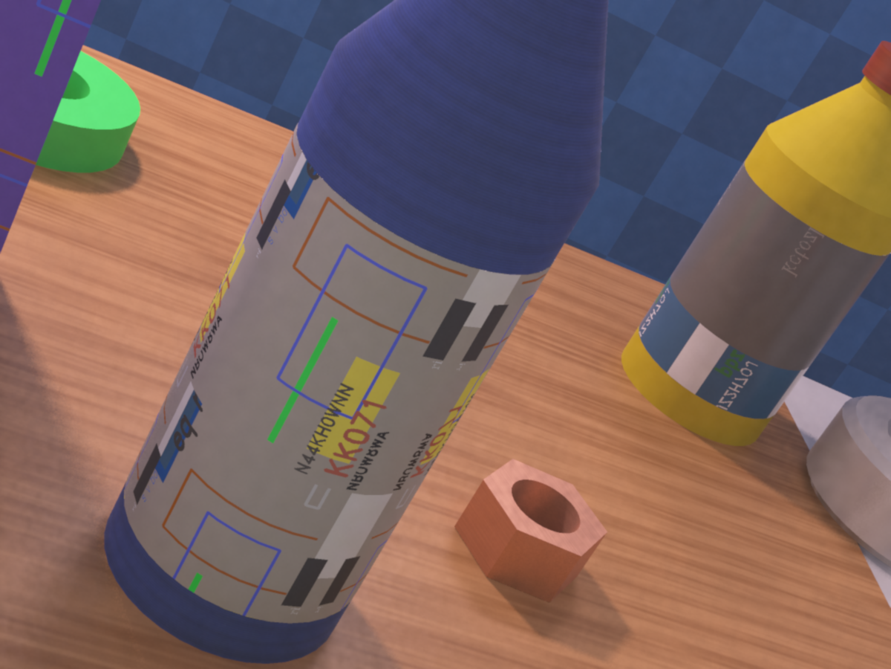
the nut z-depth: 0.455 meters
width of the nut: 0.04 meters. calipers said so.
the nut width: 0.04 meters
